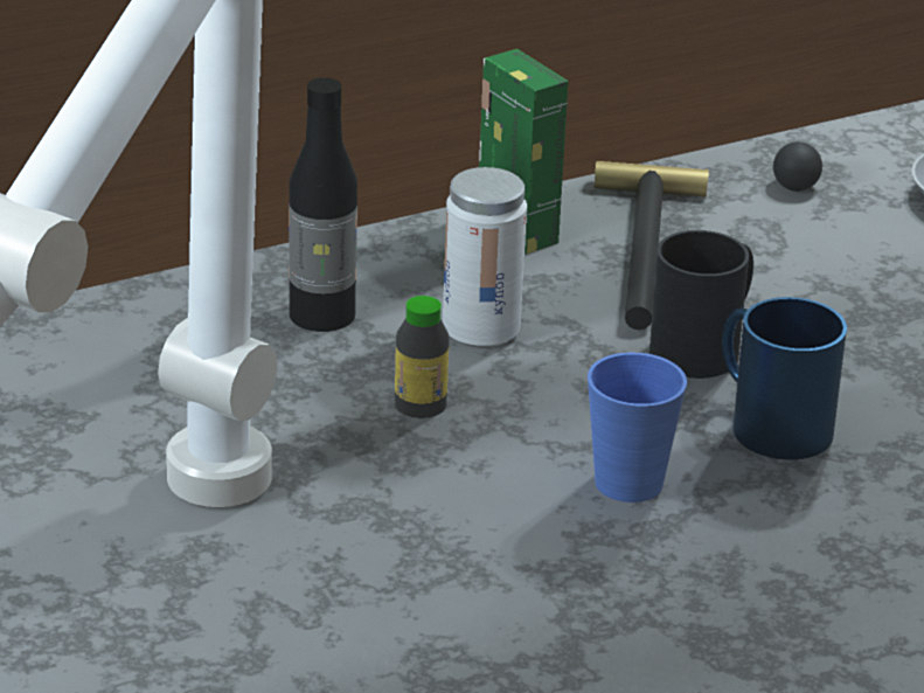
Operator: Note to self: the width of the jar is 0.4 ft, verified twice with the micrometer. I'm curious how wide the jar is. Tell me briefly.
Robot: The jar measures 0.4 ft across.
